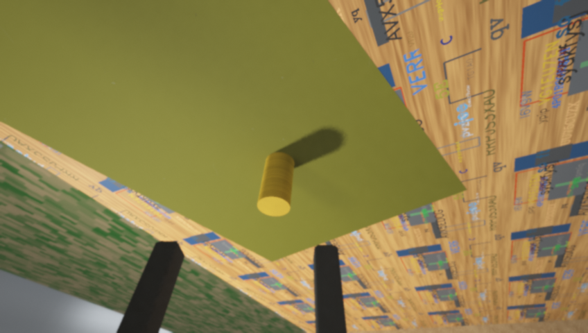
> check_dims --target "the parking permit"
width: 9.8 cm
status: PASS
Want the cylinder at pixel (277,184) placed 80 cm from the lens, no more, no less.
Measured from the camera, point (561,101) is 23.2 cm away.
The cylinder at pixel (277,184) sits 26.4 cm from the camera.
